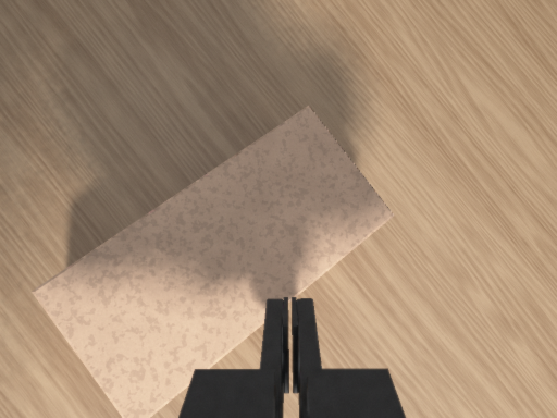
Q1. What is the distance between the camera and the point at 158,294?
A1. Looks like 5.4 inches.

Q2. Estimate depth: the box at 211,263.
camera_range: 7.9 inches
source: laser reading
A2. The answer is 7.9 inches.

